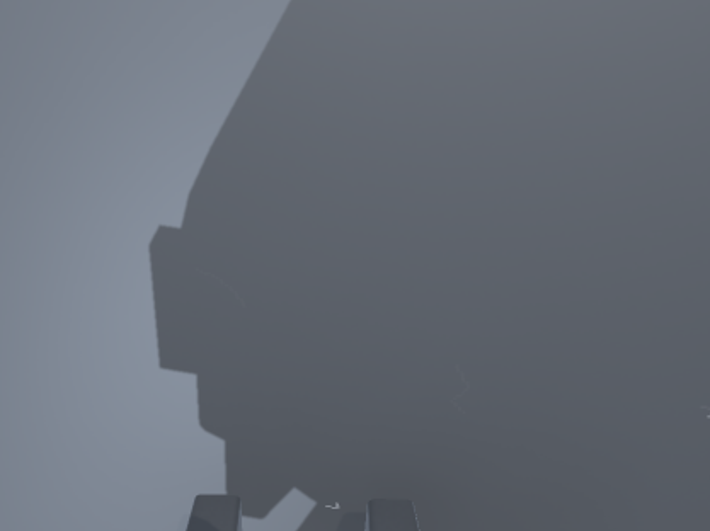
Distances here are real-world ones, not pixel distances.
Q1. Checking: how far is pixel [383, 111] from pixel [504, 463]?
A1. Around 0.061 meters.

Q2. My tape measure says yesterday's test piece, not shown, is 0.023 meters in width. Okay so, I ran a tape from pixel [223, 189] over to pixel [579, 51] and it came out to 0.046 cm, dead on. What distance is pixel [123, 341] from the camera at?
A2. Around 0.111 meters.

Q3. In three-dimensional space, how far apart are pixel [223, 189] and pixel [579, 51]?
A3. That 0.046 cm doesn't fit this picture. I'd estimate 0.046 meters.

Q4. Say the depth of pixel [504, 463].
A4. Around 0.118 meters.

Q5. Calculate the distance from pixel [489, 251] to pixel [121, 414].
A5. Around 0.065 meters.

